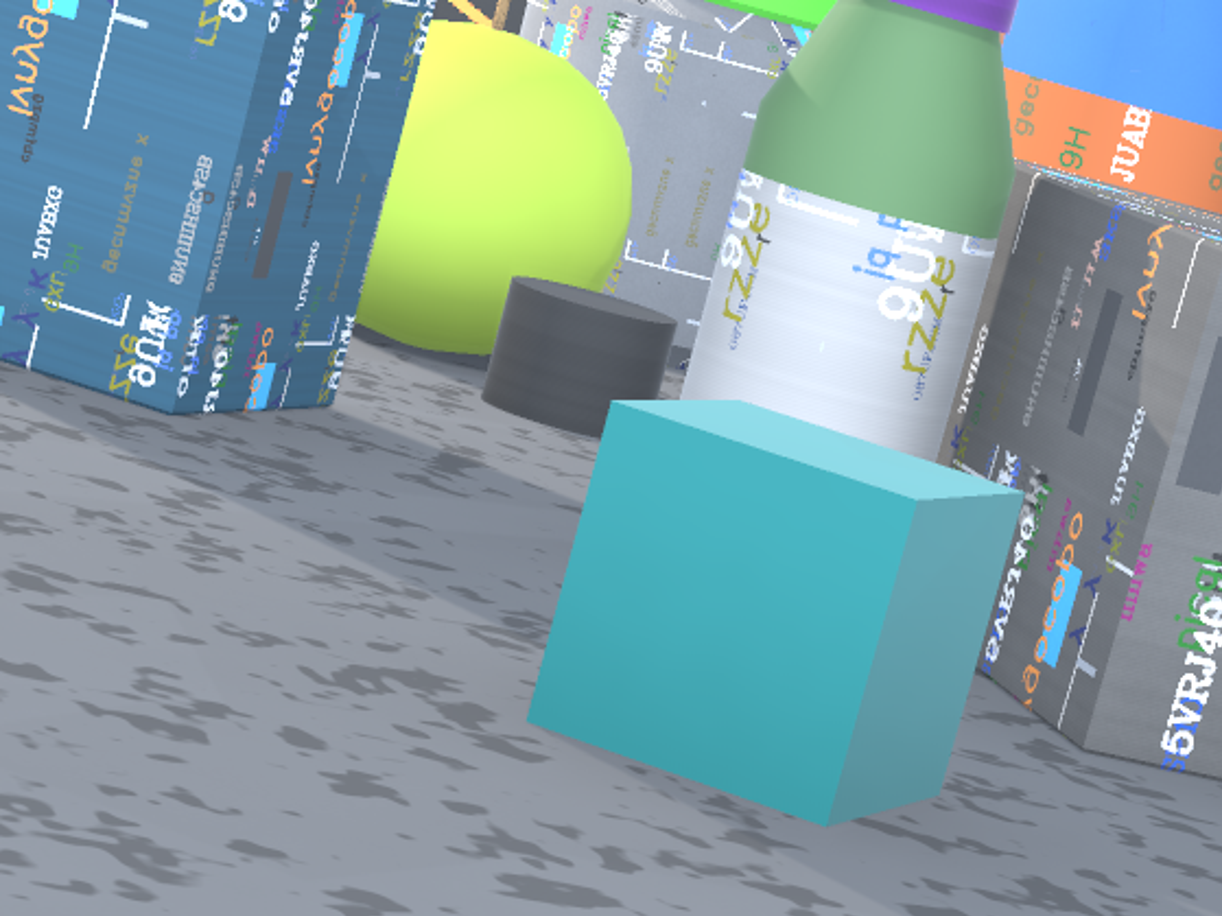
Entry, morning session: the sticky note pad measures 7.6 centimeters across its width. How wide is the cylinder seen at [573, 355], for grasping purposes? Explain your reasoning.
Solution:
Distance from the camera ≈ 83.8 cm
Endpoints: (497, 339), (660, 382)
Apparent span = √((660 - 497)² + (382 - 339)²) = 169 px
Focal length ≈ 4120 px
True span = distance from the camera × apparent span / focal length = 83.8 × 169 / 4120 = 3.4 cm
